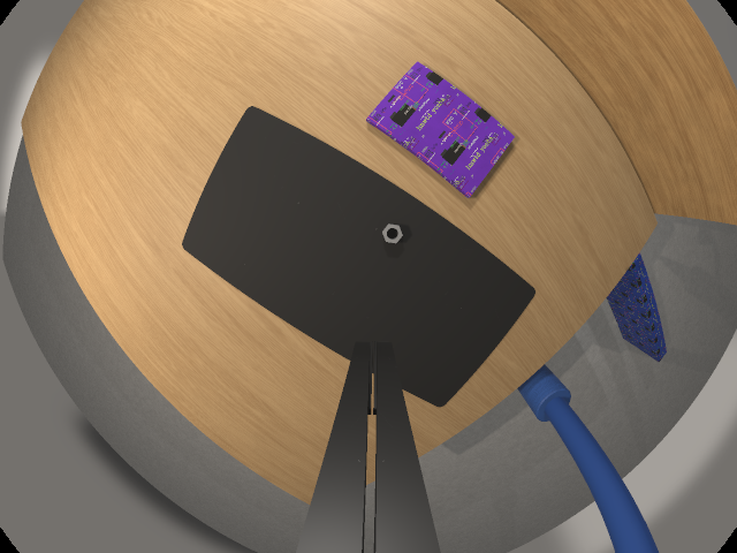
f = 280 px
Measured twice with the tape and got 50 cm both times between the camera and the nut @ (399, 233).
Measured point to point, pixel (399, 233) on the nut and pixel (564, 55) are 65.2 cm apart.
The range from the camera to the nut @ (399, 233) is 50 cm.
